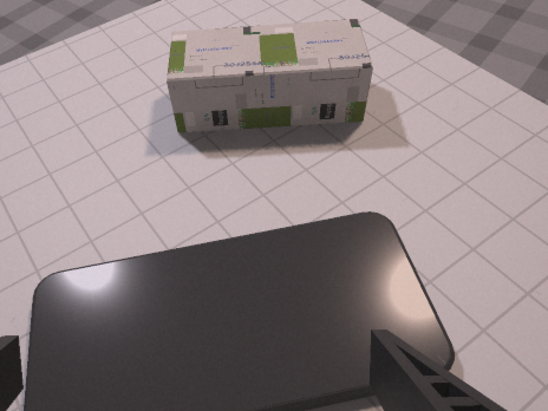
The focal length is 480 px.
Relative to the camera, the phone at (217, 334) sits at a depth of 16.3 cm.
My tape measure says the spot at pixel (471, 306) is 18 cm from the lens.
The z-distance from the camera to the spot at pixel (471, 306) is 18 cm.
